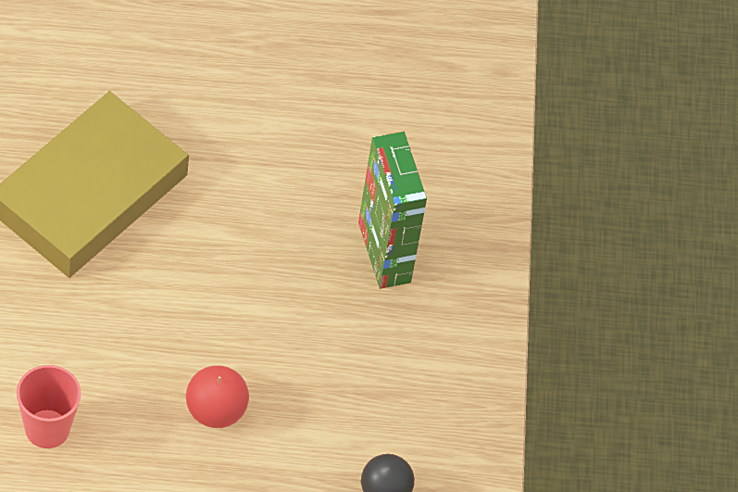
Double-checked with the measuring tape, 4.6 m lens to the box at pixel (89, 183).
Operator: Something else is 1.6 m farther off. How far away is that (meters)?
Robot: 6.2
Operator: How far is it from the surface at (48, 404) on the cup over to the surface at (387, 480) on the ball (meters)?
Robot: 0.39
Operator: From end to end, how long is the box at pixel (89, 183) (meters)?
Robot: 0.21
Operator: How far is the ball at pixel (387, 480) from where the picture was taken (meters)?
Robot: 4.41
